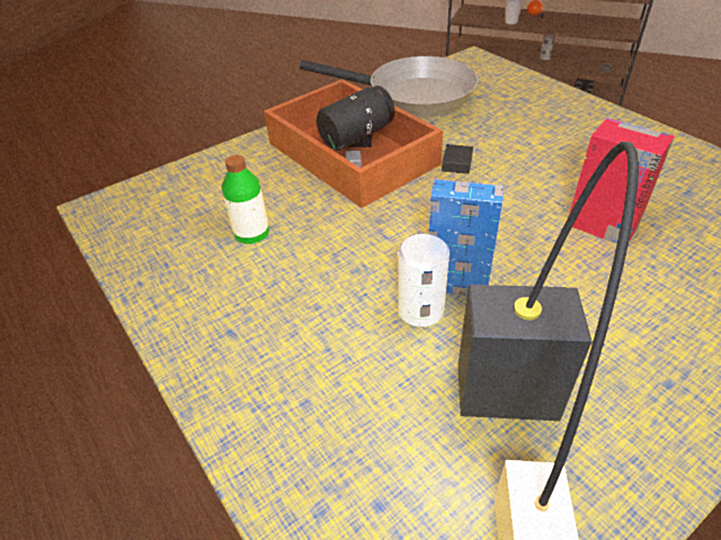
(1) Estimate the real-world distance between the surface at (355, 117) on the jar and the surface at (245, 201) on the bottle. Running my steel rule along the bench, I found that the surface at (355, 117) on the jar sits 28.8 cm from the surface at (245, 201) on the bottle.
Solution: The answer is 28.8 cm.
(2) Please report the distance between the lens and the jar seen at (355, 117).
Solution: The depth is 106.2 cm.
